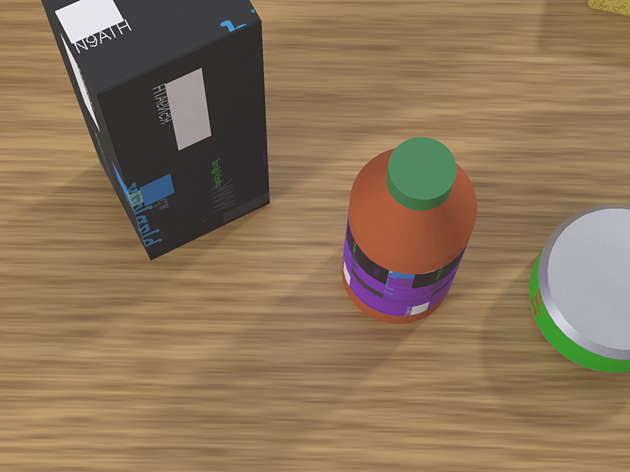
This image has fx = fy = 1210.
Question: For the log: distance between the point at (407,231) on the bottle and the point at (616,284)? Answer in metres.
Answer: 0.138 meters.

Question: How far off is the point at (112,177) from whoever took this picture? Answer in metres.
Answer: 0.639 meters.

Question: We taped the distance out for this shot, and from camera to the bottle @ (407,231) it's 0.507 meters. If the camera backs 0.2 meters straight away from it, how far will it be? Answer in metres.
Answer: 0.707 meters.

